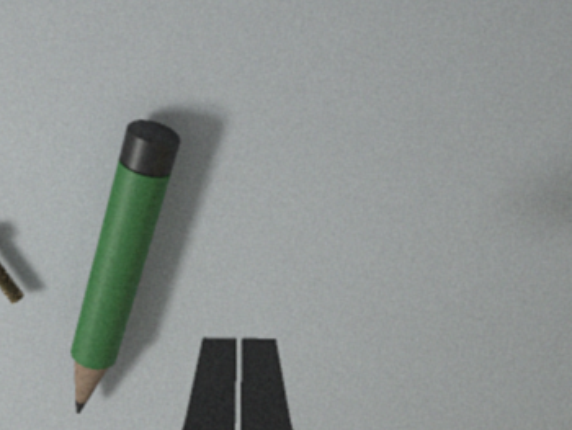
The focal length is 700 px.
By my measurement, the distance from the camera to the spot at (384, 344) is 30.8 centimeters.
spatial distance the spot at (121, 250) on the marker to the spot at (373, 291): 10.6 centimeters
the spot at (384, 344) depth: 30.8 centimeters
